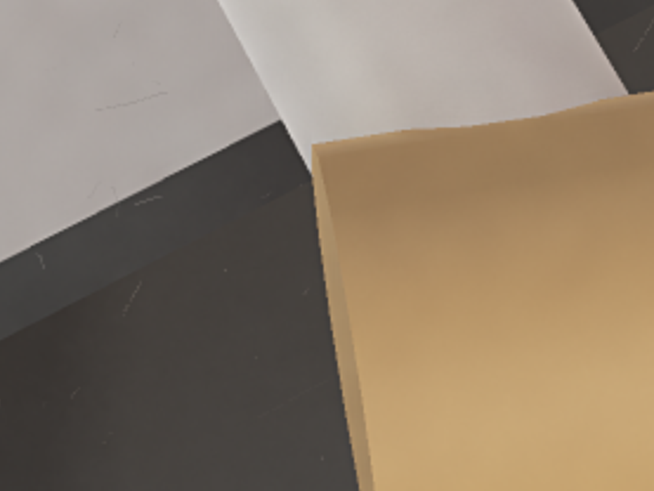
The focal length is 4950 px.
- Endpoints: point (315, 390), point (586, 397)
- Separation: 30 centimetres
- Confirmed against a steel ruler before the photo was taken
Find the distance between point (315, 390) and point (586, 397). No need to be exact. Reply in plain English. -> It's 30 centimetres, as stated.
